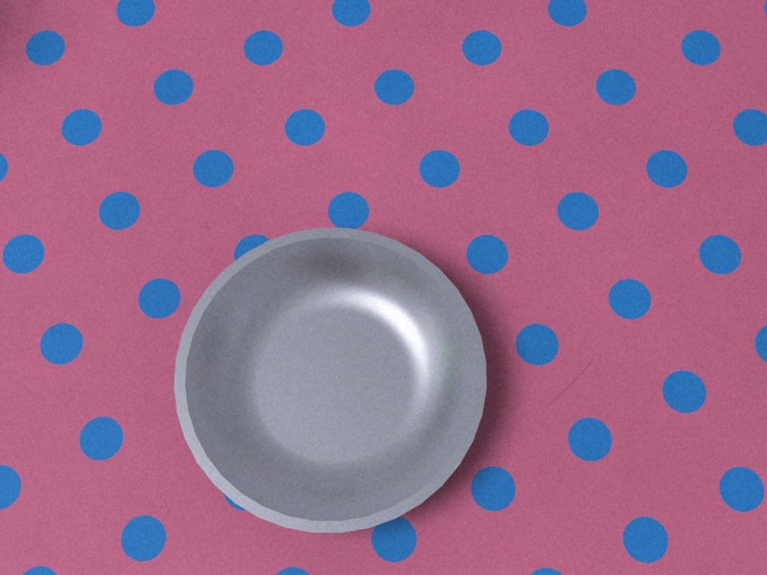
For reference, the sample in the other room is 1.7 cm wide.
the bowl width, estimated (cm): 8.4
